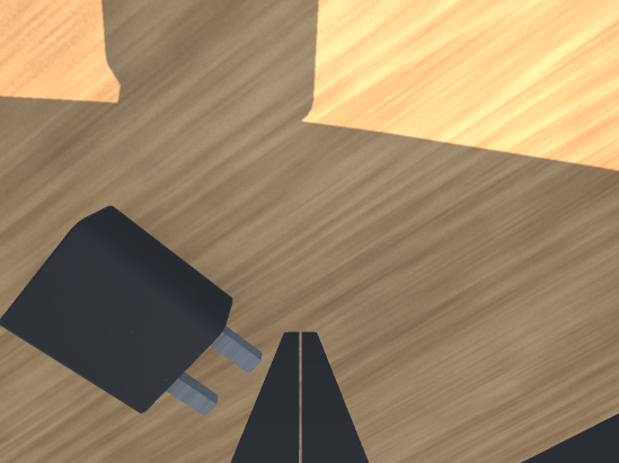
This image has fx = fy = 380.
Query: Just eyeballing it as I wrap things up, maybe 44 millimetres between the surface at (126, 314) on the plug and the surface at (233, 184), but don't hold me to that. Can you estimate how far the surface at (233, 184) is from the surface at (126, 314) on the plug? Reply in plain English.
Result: Straight-line distance, the surface at (126, 314) on the plug to the surface at (233, 184): 47 millimetres.
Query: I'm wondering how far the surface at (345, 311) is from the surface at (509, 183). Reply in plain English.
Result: Between the surface at (509, 183) and the surface at (345, 311), the distance is 66 millimetres.
